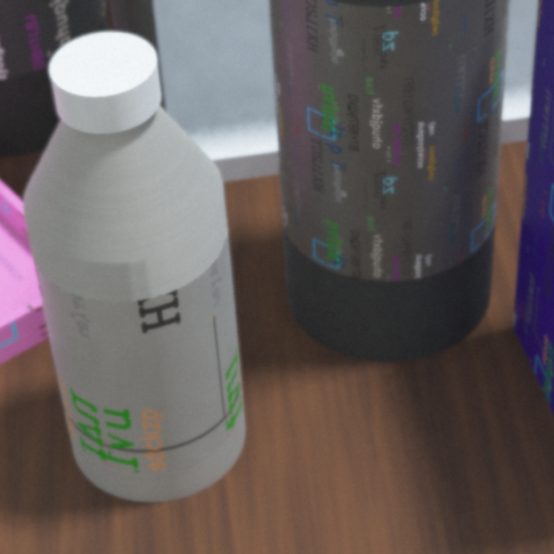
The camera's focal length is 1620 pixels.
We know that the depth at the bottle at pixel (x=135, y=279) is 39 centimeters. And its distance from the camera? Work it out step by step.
Distance from the camera = 39.0 cm (your figure)
Answer: 39.0 cm
